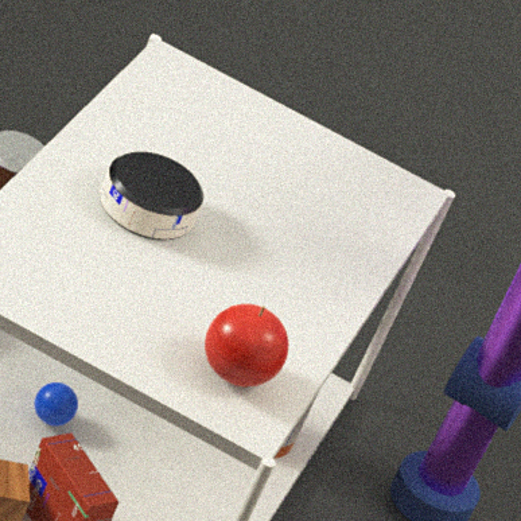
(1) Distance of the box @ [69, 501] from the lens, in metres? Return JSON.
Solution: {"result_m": 2.1}
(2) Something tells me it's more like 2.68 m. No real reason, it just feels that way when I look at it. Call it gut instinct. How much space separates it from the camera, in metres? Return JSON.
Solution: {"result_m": 2.1}
